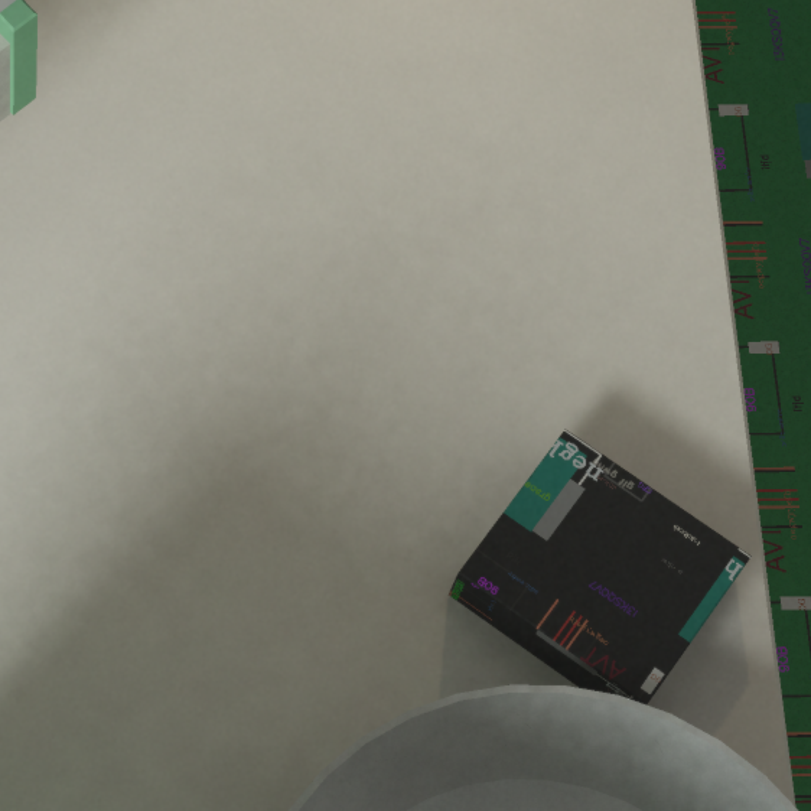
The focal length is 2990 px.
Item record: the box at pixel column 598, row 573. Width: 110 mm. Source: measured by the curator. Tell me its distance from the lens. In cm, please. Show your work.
Real span ≈ 11.0 cm (as stated)
Edges: (506, 509), (691, 640)
Span in the image = sqrt((691 - 506)^2 + (640 - 509)^2) = 227 px
Depth = focal length * real span / span in the image = 2990 * 11.0 / 227 = 144.9 cm
